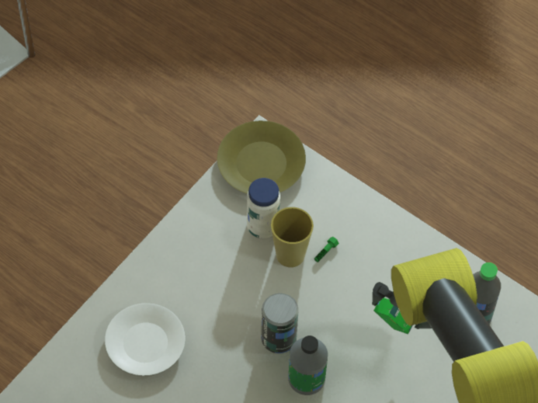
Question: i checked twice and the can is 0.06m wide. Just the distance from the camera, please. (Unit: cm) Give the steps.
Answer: True span ≈ 6.0 cm (as stated)
Endpoints: (262, 322), (297, 324)
Apparent span = sqrt((297 - 262)^2 + (324 - 322)^2) = 35 px
Focal length ≈ 1650 px
Distance = focal length * true span / apparent span = 1650 * 6.0 / 35 = 282.9 cm
